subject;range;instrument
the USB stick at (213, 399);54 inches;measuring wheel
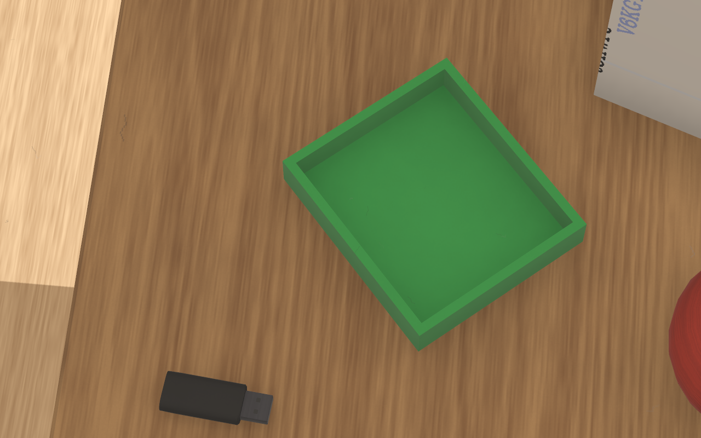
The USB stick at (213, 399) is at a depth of 54 inches.
